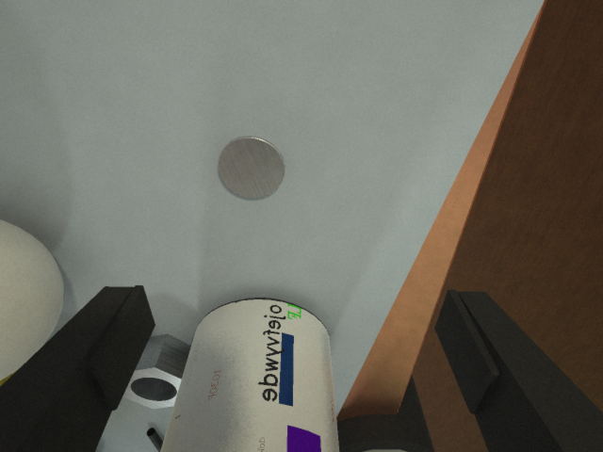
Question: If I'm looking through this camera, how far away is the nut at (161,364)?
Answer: 17.5 cm.

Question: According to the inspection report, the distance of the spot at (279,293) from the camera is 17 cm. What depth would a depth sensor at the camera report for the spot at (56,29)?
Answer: 10.2 cm.

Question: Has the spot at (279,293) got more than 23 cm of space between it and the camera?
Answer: No.

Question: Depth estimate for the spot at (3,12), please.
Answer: 9.9 cm.

